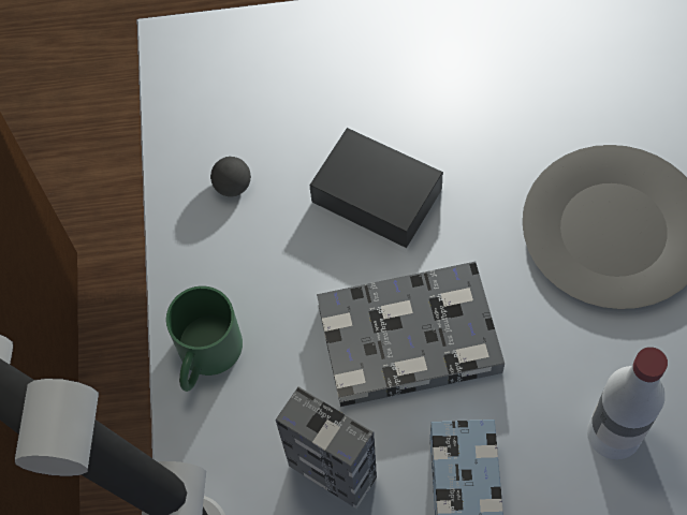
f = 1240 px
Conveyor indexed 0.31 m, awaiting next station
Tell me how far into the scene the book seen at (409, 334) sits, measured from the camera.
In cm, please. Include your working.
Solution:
Actual span ≈ 19.1 cm
Edges: (328, 350), (490, 316)
Span in the image = √((490 − 328)² + (350 − 316)²) = 166 px
Distance from the camera = focal length × actual span / span in the image = 1240 × 19.1 / 166 = 142.7 cm
